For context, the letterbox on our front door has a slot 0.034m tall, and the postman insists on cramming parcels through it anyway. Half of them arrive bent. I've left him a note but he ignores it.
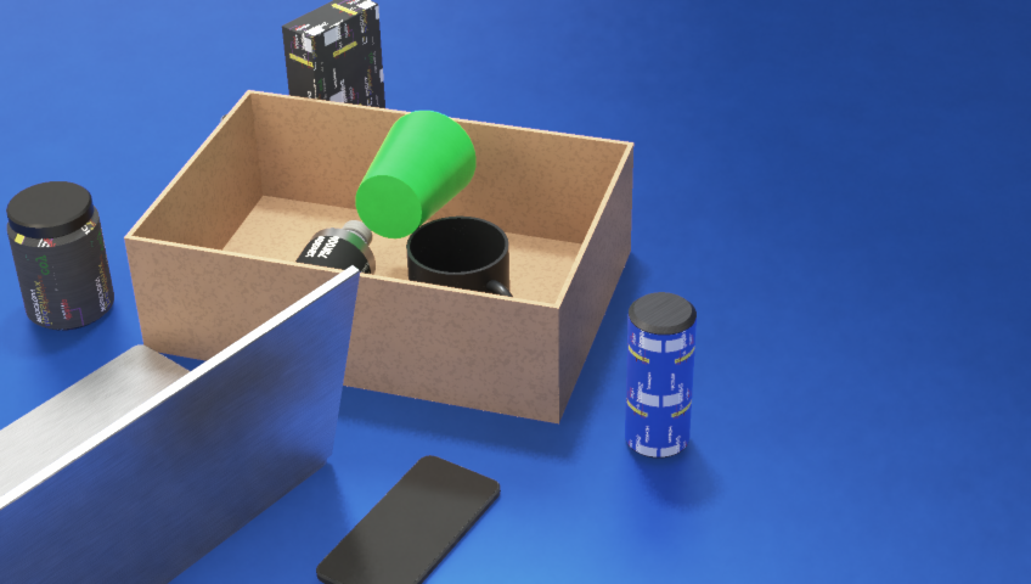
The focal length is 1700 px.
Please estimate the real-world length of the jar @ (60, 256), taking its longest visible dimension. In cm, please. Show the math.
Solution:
Distance ≈ 151.7 cm
Endpoints: (43, 182), (77, 327)
Span in pixels = √((77 − 43)² + (327 − 182)²) = 149 px
True span = distance × span in pixels / focal length = 151.7 × 149 / 1700 = 13.3 cm
